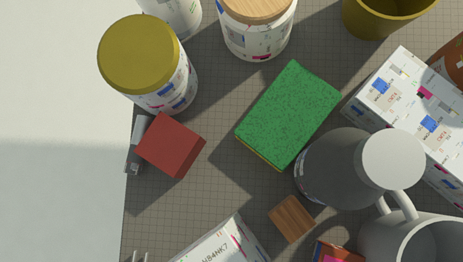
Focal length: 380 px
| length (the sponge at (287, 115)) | 4 inches |
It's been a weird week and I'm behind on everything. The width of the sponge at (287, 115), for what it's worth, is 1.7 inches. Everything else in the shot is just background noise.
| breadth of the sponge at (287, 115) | 1.7 inches |
